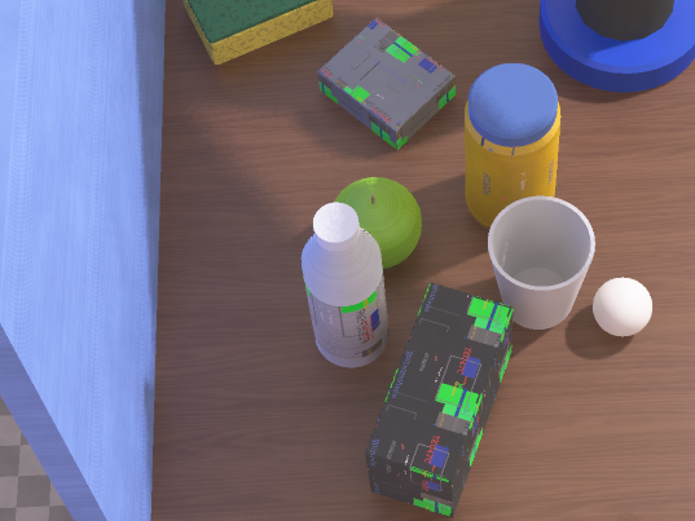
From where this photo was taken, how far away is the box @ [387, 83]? 1.43 meters
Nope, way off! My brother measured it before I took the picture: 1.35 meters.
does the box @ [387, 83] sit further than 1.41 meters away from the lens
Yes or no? no
